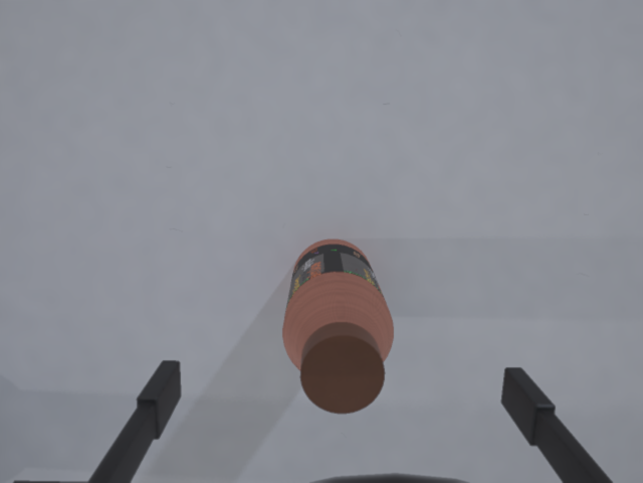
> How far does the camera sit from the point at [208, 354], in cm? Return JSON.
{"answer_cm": 30.5}
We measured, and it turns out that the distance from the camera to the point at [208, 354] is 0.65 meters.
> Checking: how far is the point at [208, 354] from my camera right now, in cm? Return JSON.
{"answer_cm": 65}
